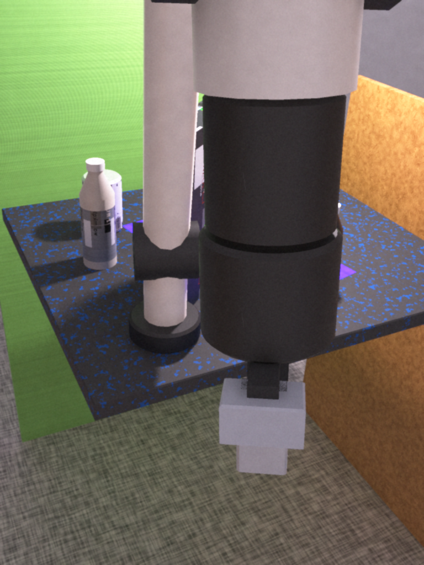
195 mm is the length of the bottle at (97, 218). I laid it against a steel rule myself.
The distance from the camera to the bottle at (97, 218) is 1031 mm.
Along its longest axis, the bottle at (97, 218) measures 195 mm.
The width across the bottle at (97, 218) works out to 58 mm.
